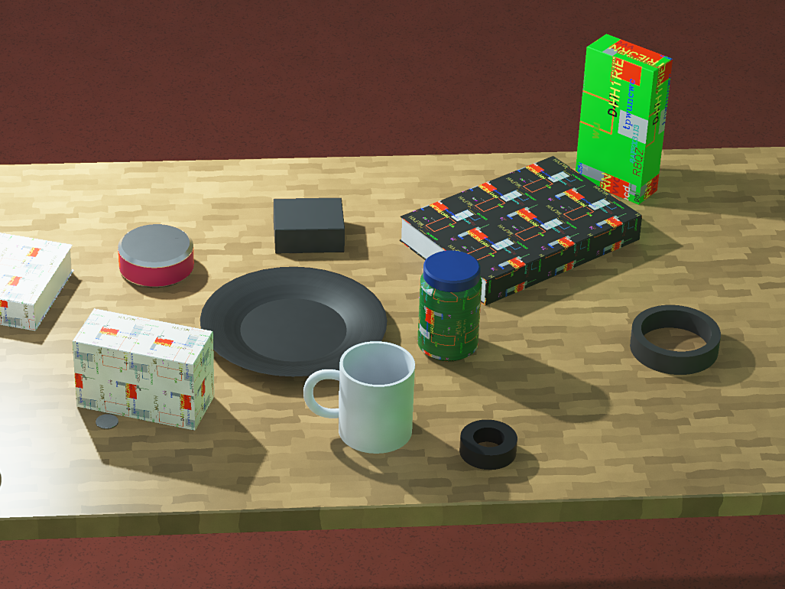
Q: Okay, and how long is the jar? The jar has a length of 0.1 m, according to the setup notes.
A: 0.1 m
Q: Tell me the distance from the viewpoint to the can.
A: 2.11 m
